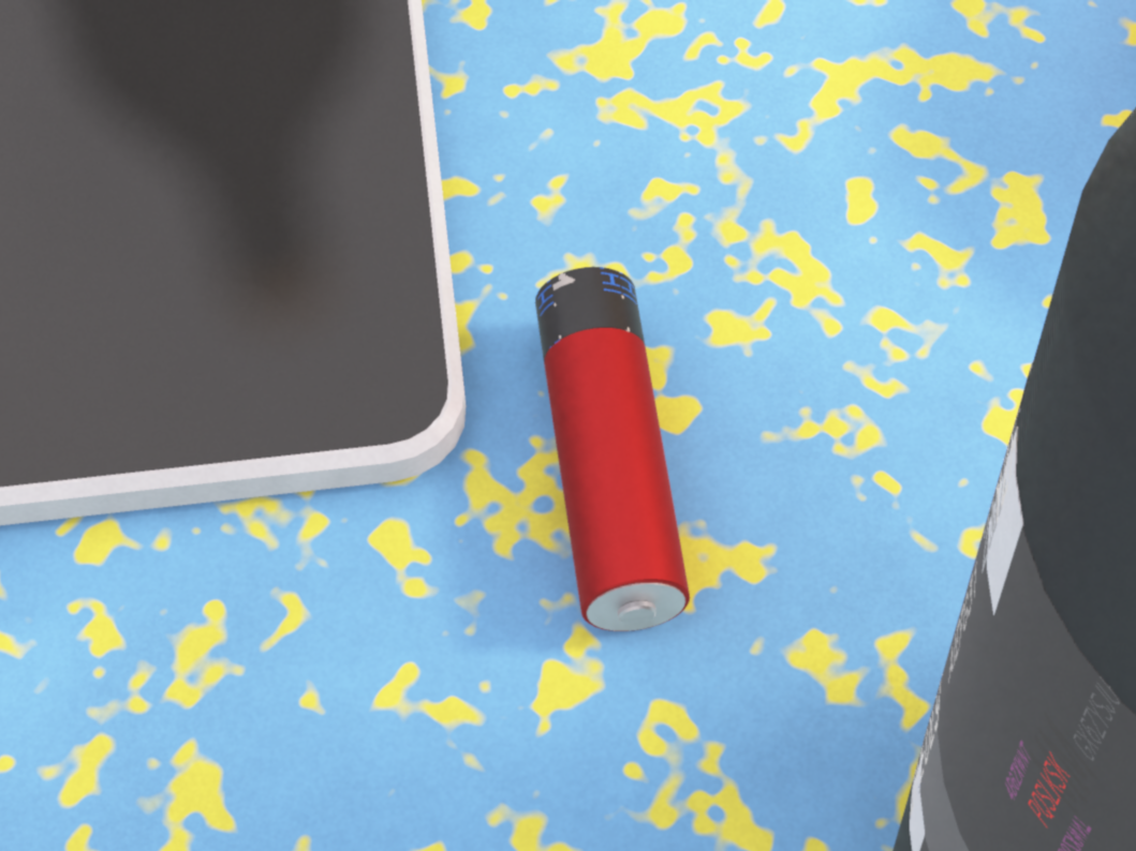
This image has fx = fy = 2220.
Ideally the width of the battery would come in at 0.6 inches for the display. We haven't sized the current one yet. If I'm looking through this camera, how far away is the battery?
11.5 inches.

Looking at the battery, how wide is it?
0.5 inches.

